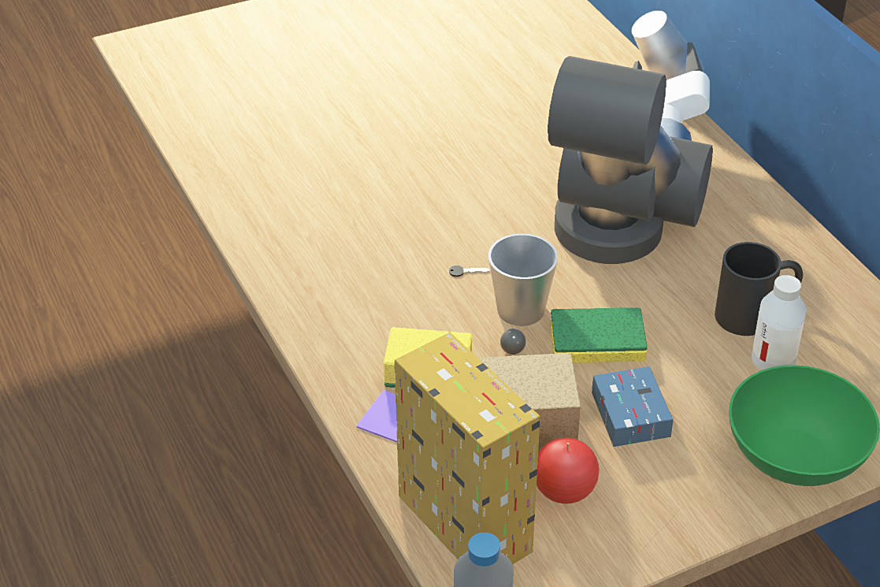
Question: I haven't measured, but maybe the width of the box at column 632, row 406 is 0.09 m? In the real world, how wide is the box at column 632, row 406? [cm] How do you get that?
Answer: Distance from the camera ≈ 175.8 cm
Edges: (600, 411), (664, 400)
Span in pixels = √((664 − 600)² + (411 − 400)²) = 65 px
Focal length ≈ 1570 px
True span = distance from the camera × span in pixels / focal length = 175.8 × 65 / 1570 = 7.3 cm
